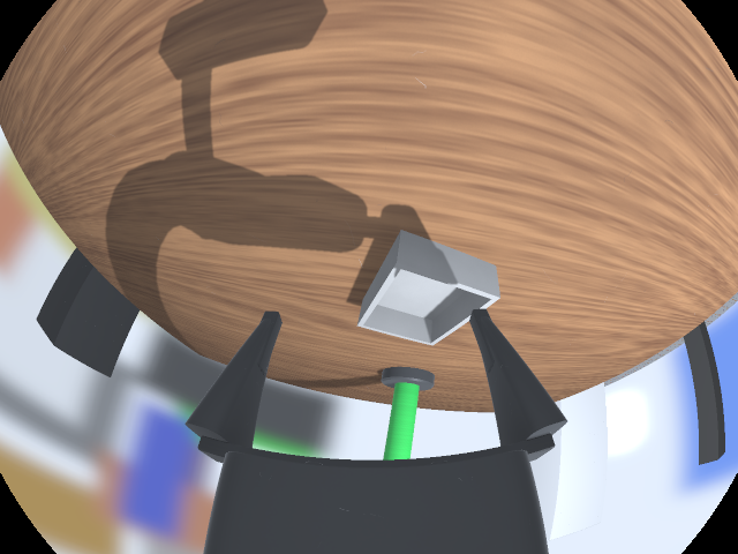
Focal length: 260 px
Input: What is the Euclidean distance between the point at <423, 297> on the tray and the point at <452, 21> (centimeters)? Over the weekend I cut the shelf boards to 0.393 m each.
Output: 18.9 centimetres
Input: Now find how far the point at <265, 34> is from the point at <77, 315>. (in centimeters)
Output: 199 centimetres
